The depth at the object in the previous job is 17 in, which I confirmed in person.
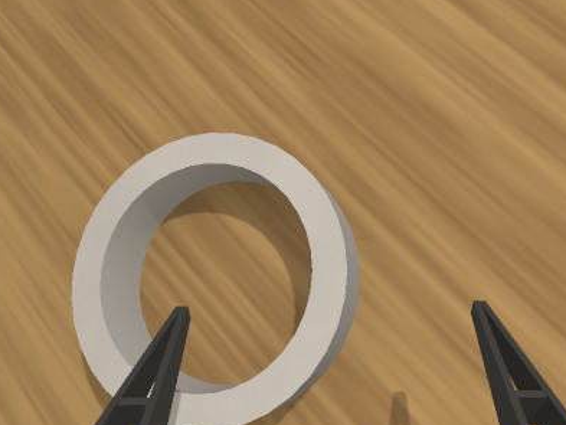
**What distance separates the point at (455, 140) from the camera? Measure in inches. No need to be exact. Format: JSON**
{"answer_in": 7}

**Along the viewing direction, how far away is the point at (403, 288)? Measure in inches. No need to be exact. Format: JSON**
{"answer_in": 7}

